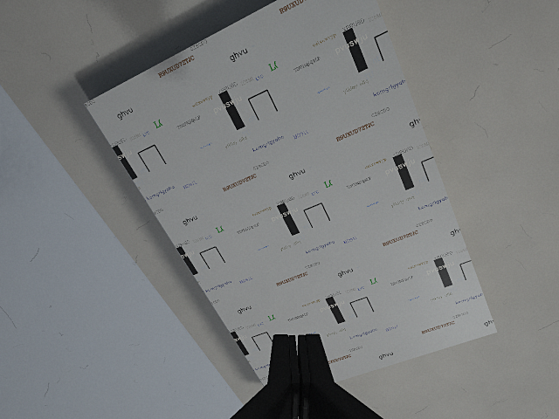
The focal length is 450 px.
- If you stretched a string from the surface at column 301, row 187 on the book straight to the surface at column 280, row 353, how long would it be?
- 113 millimetres
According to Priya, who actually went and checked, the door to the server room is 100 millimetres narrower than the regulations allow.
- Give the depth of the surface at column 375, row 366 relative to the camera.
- 274 millimetres
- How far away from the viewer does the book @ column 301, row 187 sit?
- 230 millimetres
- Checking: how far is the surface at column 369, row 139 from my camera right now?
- 218 millimetres
